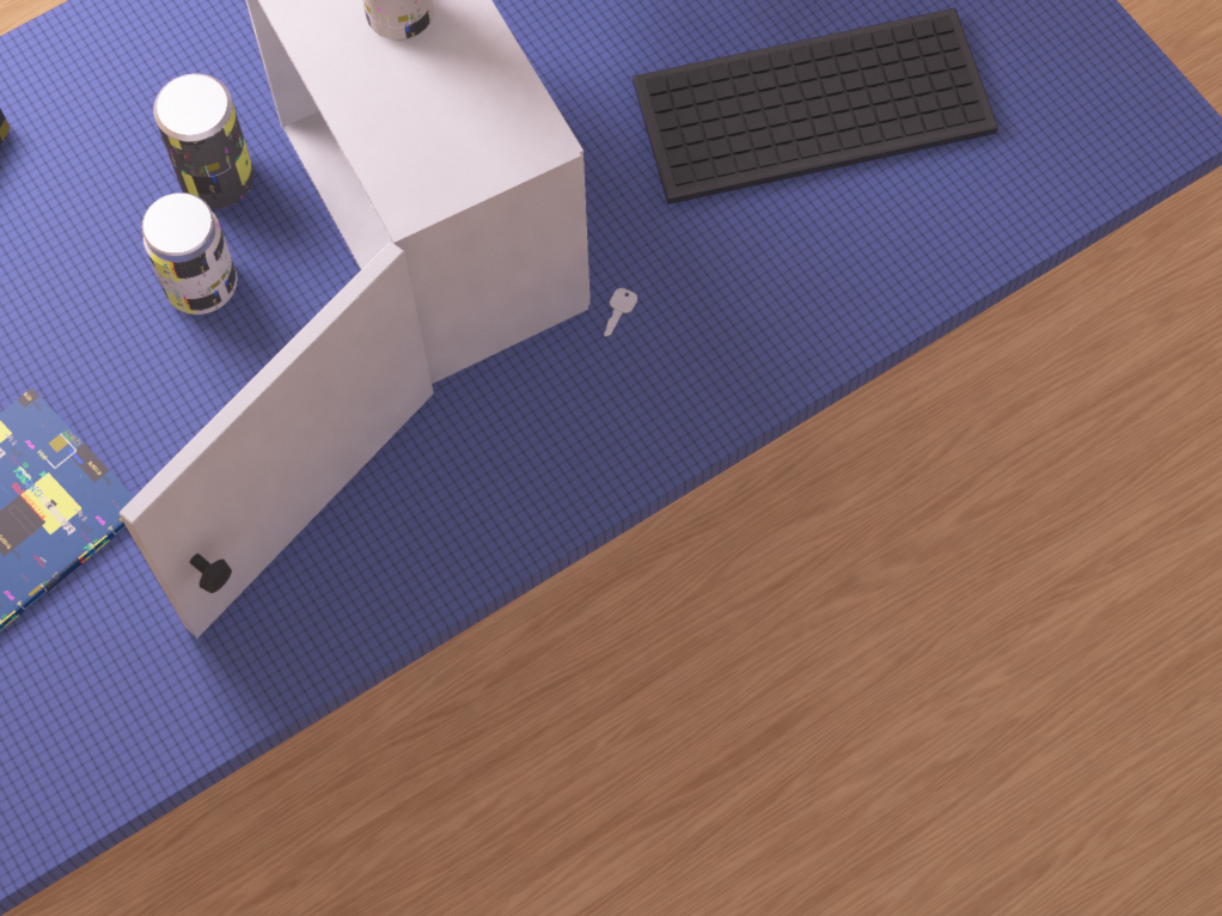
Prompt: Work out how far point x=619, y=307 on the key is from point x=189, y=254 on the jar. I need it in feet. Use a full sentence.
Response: Measured point to point, point x=619, y=307 on the key and point x=189, y=254 on the jar are 1.2 ft apart.

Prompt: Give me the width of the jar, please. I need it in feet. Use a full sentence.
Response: In reality, the jar is 0.2 ft wide.

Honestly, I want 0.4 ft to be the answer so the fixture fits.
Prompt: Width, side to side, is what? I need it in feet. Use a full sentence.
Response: The jar has a width of 0.2 ft.

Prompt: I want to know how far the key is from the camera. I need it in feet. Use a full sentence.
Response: The distance between the lens and the key is 6.3 ft.

